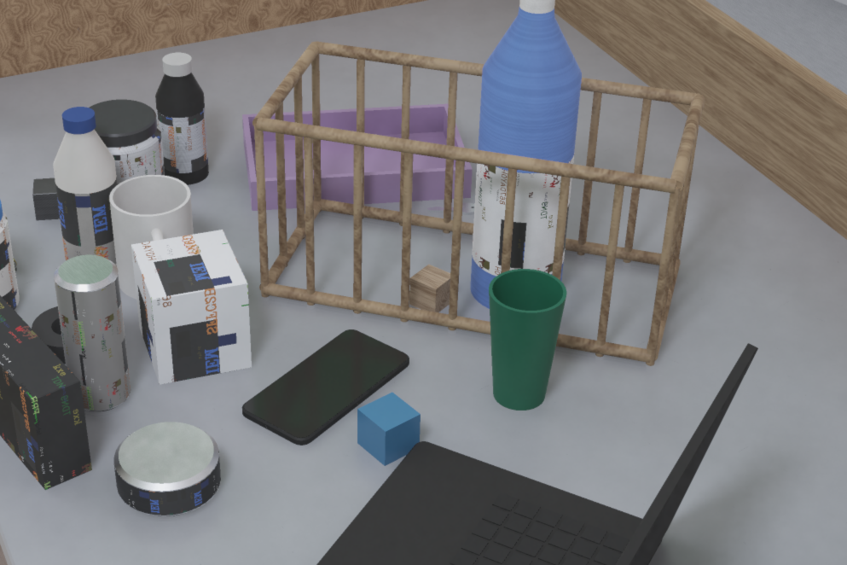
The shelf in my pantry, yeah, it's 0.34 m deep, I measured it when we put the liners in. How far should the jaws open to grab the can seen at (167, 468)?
0.08 m wide.
